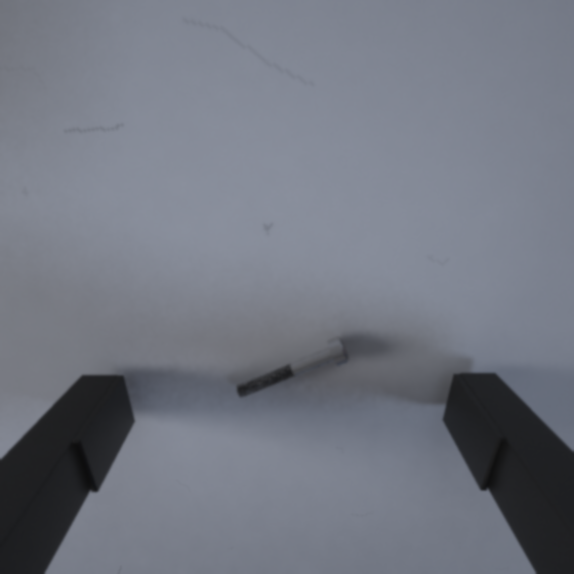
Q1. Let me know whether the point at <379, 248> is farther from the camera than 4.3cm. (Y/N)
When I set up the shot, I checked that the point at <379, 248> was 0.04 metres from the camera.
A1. N.

